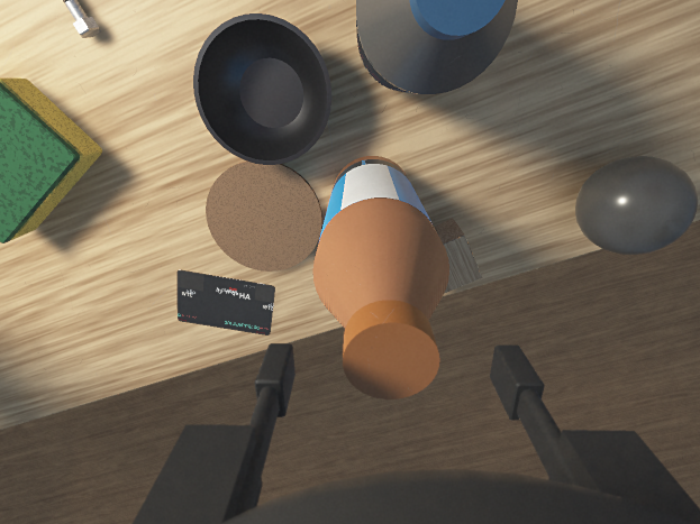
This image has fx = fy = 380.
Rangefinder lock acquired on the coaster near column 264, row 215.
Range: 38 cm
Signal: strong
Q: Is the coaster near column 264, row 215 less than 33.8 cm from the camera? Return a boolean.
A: False
